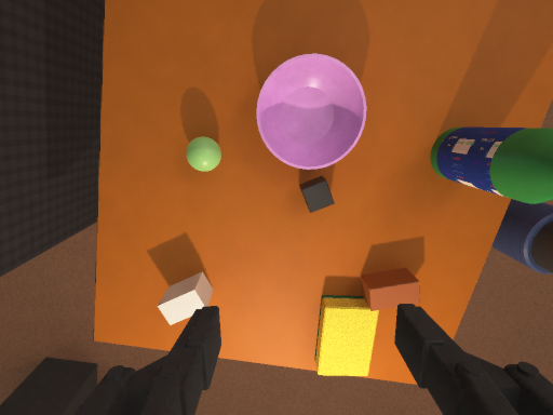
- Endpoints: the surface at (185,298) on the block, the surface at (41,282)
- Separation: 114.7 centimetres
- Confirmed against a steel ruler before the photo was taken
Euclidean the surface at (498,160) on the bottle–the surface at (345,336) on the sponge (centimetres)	28.2
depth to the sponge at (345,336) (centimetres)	40.7
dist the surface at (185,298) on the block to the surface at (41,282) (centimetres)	114.7
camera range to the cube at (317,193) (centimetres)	35.1
